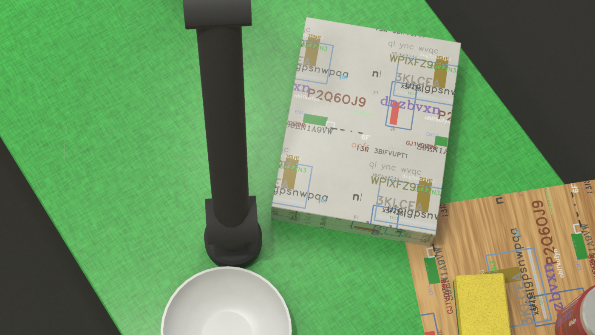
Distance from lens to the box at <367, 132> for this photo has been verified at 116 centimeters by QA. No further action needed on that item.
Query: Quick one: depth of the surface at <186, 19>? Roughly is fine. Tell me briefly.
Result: The depth is 81 centimeters.
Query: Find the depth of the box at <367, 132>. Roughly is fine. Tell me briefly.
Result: 116 centimeters from the camera.
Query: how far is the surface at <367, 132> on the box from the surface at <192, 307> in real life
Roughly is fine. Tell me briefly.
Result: I get 25 centimeters.
